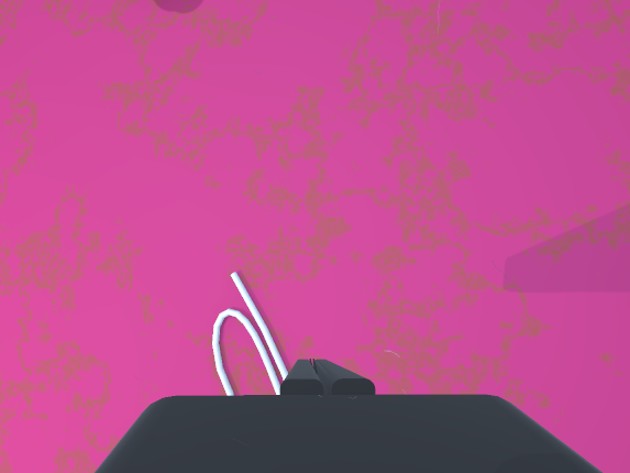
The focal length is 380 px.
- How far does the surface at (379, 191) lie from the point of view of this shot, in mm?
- 241 millimetres
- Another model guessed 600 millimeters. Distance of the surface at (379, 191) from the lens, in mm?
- 241 millimetres
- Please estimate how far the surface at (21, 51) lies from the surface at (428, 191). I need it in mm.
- 366 millimetres
